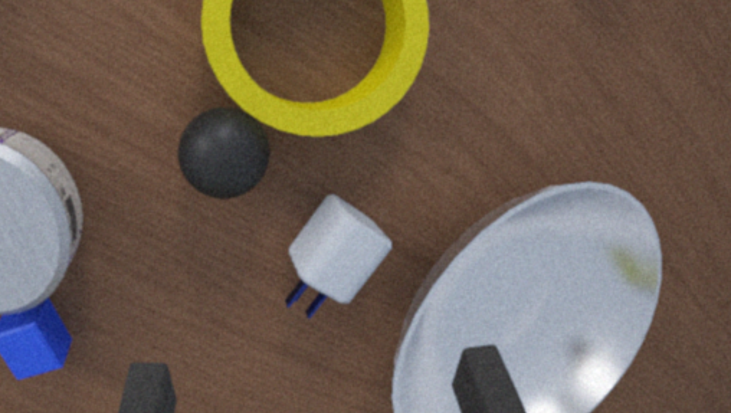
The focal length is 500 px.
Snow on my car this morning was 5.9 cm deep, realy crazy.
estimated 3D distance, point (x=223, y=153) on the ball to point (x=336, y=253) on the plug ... 6.7 cm
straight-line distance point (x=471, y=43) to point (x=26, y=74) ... 21.8 cm
